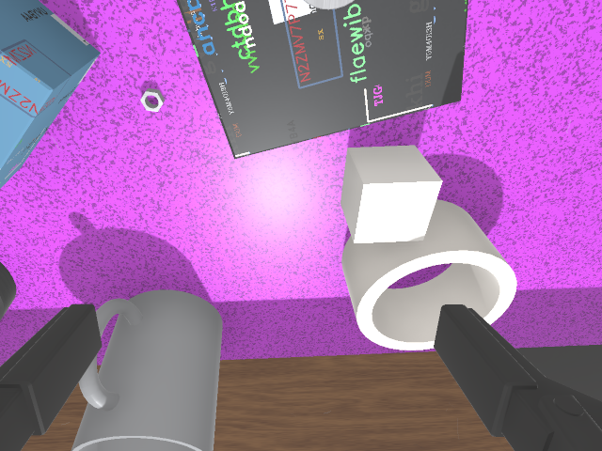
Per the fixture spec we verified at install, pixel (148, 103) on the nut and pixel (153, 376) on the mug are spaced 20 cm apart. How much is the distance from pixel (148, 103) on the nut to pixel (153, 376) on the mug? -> 20 cm
